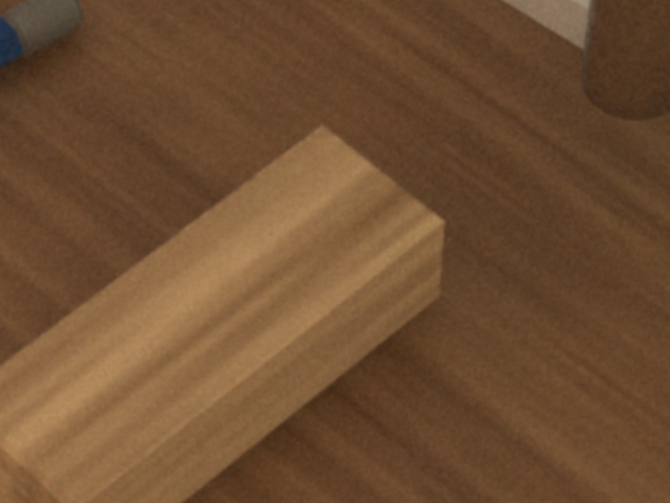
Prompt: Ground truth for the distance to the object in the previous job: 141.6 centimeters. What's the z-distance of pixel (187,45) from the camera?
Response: 48.9 centimeters.

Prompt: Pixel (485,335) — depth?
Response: Looks like 45.2 centimeters.

